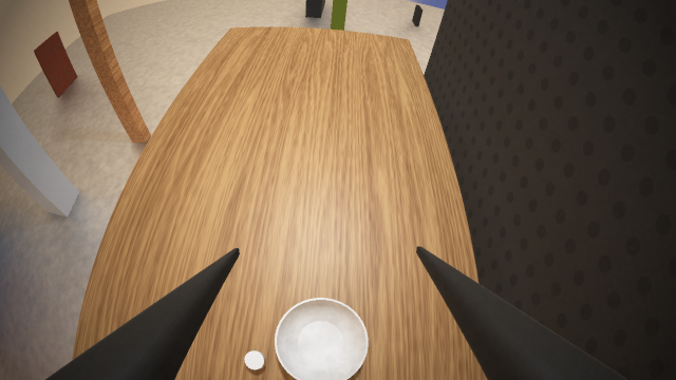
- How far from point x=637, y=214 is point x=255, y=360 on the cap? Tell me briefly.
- Straight-line distance, point x=255, y=360 on the cap to point x=637, y=214: 23.2 inches.
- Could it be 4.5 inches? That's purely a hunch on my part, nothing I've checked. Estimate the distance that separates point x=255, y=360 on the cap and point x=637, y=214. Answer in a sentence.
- As the crow flies, point x=255, y=360 on the cap to point x=637, y=214 is 23.2 inches.
